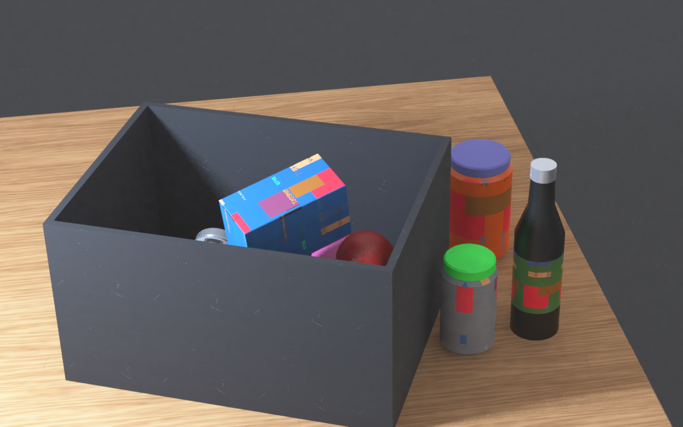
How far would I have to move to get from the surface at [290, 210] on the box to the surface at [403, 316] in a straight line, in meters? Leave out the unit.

0.17

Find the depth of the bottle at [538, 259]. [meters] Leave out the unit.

1.77

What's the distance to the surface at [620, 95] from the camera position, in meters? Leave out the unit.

4

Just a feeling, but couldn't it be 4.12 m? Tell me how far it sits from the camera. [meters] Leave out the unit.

4

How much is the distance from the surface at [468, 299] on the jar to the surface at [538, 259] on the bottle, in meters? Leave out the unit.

0.1

